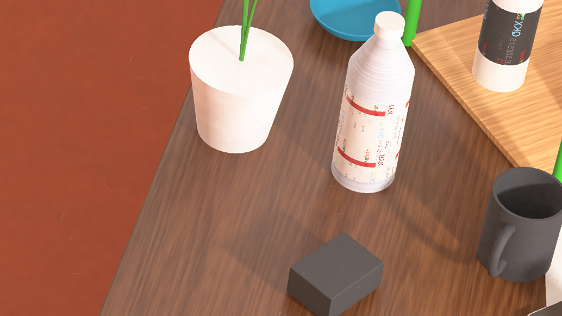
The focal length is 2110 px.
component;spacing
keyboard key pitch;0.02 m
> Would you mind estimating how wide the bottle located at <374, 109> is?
Probably around 0.07 m.
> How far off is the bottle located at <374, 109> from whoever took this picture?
I'd estimate 2.14 m.
